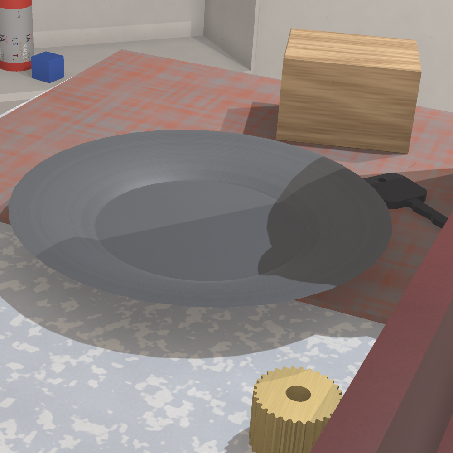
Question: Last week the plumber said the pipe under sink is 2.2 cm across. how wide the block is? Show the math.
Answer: Depth ≈ 46.2 cm
Edge pixels: (281, 83), (417, 97)
Size in pixels = √((417 − 281)² + (97 − 83)²) = 137 px
Focal length ≈ 940 px
Actual size = depth × size in pixels / focal length = 46.2 × 137 / 940 = 6.7 cm
